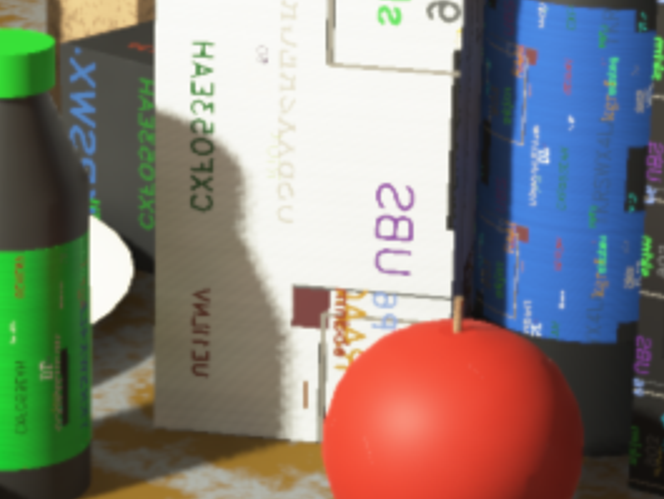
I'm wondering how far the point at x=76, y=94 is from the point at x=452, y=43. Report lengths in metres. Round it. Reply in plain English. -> Measured in 3D, the distance from the point at x=452, y=43 to the point at x=76, y=94 is 0.25 m.
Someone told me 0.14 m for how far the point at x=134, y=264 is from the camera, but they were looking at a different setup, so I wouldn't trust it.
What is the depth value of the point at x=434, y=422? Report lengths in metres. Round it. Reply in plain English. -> The point at x=434, y=422 has a depth from the camera of 0.82 m.
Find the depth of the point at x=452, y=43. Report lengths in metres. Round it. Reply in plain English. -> The z-distance from the camera to the point at x=452, y=43 is 0.9 m.
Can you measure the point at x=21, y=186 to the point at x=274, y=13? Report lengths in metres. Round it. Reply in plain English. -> A string stretched from the point at x=21, y=186 to the point at x=274, y=13 would measure 0.1 m.
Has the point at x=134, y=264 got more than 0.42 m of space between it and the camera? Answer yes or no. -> Yes
